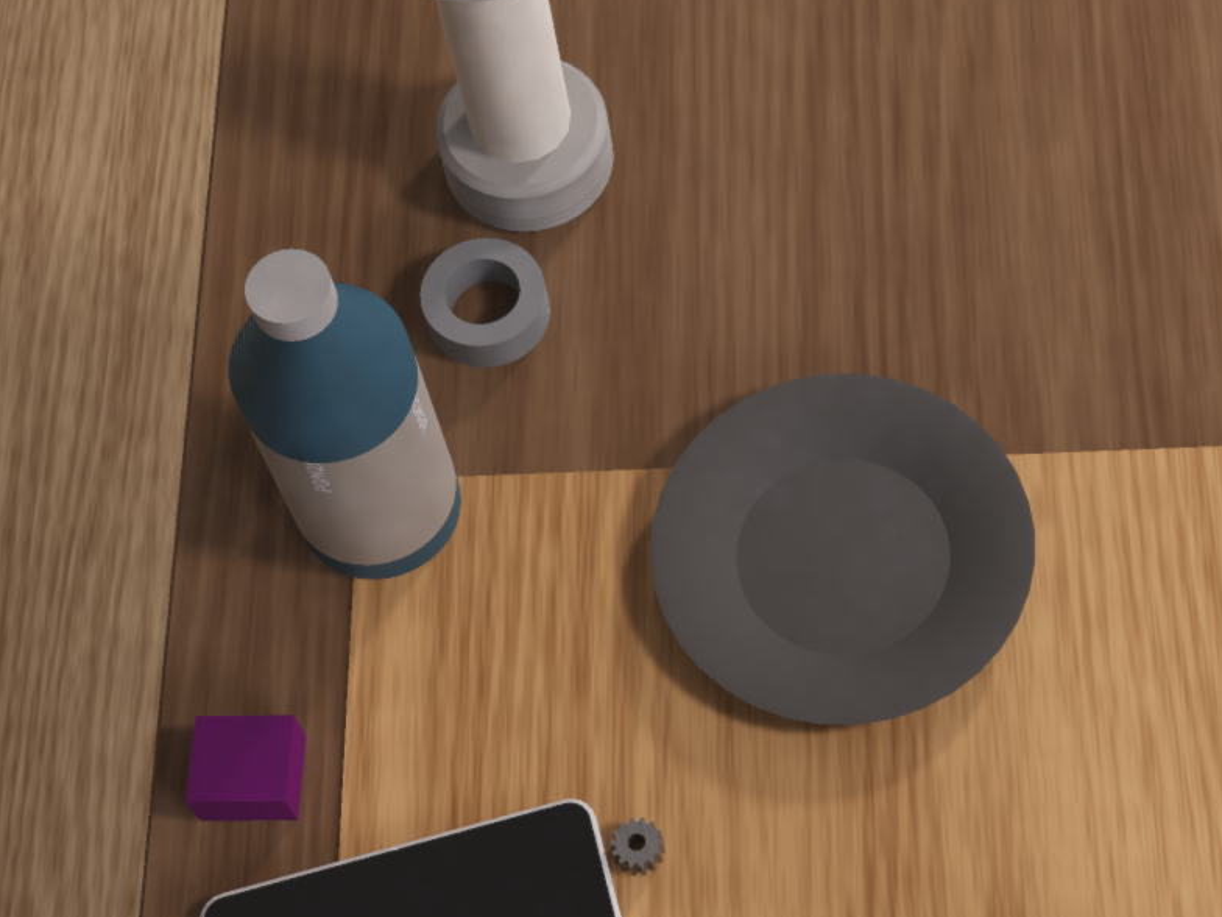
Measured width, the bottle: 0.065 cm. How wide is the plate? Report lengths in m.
0.155 metres

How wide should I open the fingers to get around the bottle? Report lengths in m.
It looks closer to 0.065 metres, so I'd double-check that 0.065 cm.

